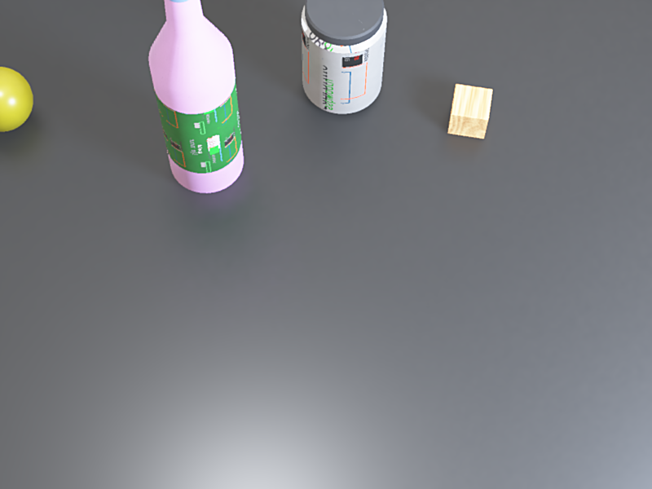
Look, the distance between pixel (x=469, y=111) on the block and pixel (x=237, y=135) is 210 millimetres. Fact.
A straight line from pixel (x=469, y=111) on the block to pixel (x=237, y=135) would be 210 millimetres long.
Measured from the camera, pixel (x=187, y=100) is 965 millimetres away.
